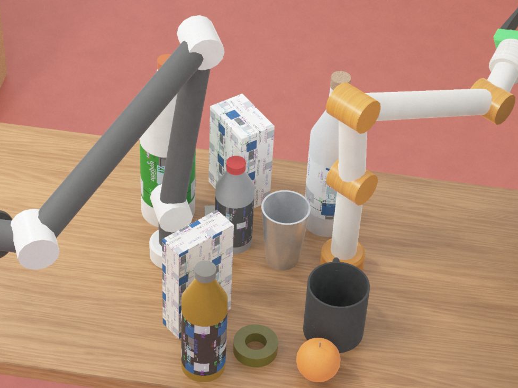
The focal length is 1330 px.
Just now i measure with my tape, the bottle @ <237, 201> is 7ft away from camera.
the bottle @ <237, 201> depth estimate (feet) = 7
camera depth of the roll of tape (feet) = 7
